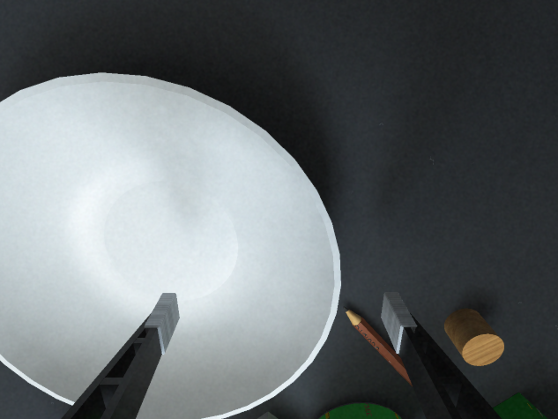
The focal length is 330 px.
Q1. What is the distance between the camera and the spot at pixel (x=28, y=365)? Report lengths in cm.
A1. 17.4 cm.

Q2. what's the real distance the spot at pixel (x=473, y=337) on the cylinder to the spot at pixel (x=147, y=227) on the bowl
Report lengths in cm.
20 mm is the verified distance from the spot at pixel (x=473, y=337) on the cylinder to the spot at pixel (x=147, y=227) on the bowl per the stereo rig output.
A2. It looks closer to 20 cm, so I'd double-check that 20 mm.

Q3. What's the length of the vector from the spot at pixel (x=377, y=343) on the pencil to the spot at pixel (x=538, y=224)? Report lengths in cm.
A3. 11.9 cm.

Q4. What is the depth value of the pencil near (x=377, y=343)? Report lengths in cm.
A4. 21.2 cm.

